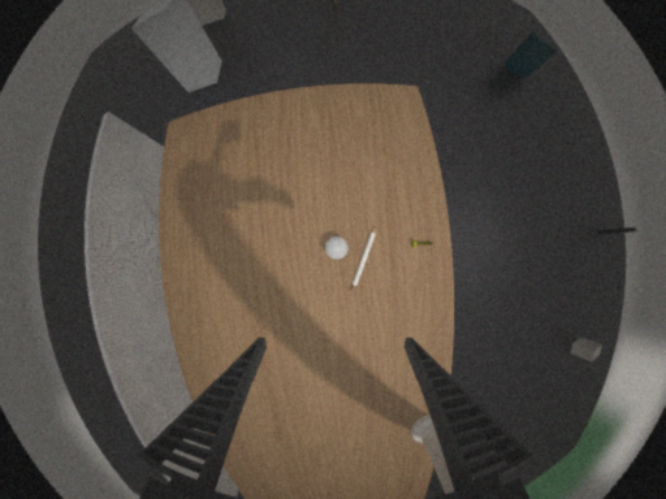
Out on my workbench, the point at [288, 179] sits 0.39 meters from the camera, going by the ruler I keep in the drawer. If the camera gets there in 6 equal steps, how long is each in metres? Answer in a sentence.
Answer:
Going by the figure you gave, it's 0.065 meters.
